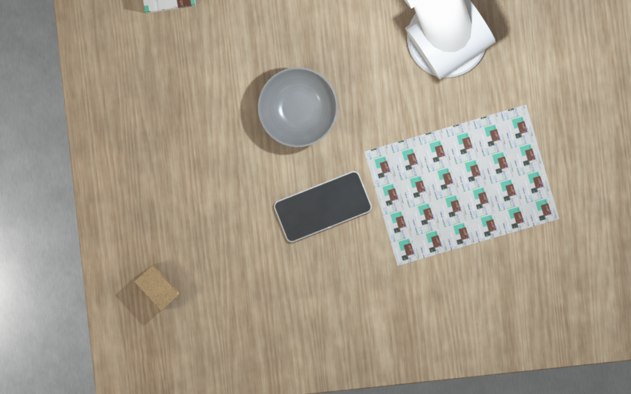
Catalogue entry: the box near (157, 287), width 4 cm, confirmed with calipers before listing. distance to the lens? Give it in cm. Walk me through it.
True size = 4.0 cm, as given
Opposite edges: (148, 296), (166, 278)
Size in the image = √((166 - 148)² + (296 - 278)²) = 25 px
Focal length ≈ 2550 px
Depth = focal length · true size / size in the image = 2550 · 4.0 / 25 = 408.0 cm
